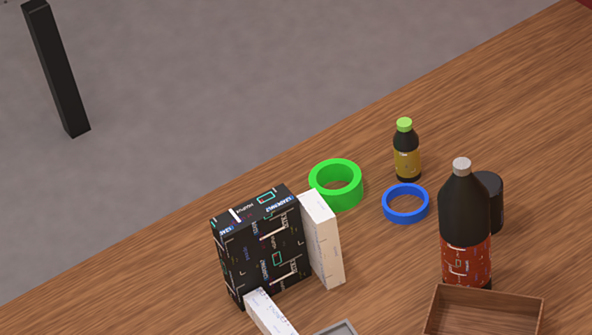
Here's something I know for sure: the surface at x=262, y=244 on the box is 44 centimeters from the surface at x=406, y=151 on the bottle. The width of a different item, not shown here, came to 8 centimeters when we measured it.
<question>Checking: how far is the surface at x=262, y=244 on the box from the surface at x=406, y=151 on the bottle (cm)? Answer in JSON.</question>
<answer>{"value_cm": 44}</answer>
